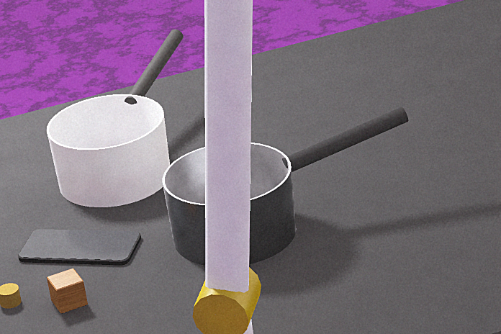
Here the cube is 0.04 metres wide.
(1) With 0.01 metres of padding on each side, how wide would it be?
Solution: 0.06 metres
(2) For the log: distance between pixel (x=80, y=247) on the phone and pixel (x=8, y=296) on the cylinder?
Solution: ~0.14 metres
